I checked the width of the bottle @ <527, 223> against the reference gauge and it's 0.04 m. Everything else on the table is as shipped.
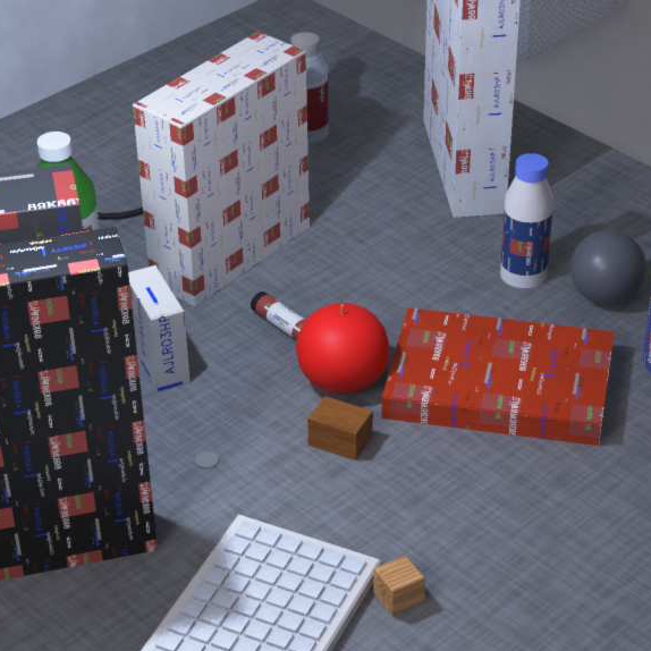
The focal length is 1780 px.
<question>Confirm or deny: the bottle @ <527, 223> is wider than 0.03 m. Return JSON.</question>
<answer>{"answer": true}</answer>
